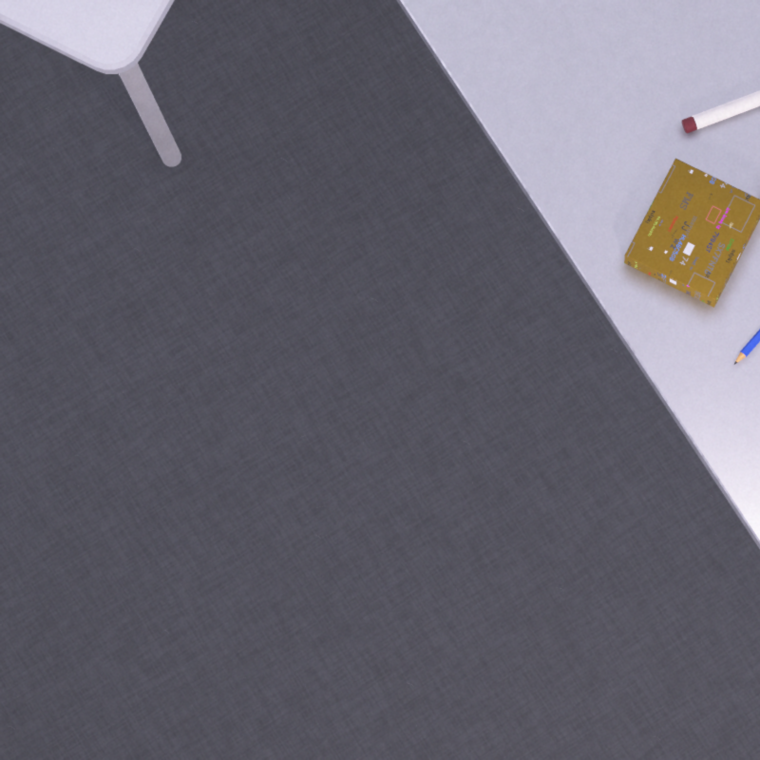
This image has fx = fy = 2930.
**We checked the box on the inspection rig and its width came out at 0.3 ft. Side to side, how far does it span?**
0.3 ft

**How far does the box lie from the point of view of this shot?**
roughly 8.6 ft

